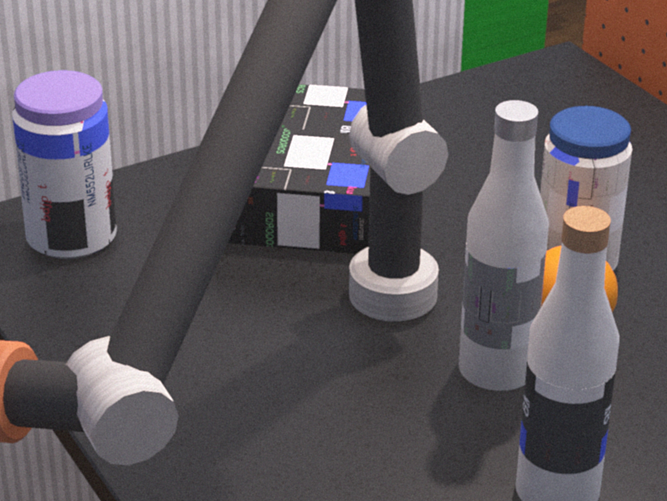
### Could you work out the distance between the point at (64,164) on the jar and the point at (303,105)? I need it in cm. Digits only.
26.1

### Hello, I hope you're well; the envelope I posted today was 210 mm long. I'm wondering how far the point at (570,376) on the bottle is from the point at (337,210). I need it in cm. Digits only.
37.2

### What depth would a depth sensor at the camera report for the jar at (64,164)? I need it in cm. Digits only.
138.3

